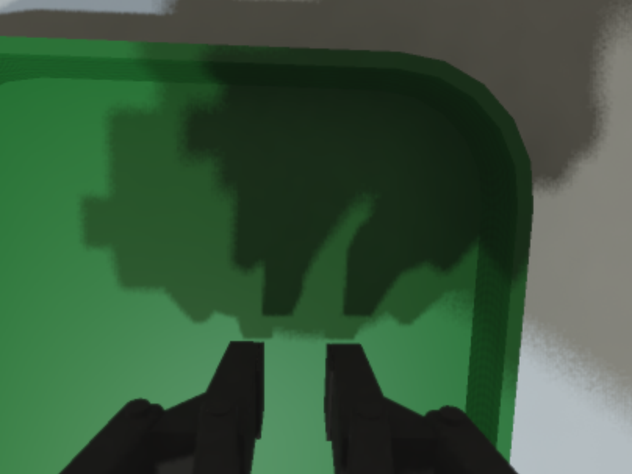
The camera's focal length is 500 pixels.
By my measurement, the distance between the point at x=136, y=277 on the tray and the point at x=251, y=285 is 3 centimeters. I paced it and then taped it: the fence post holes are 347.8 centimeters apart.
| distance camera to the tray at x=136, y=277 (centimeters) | 12.9 |
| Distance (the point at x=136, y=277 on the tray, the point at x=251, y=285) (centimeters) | 3 |
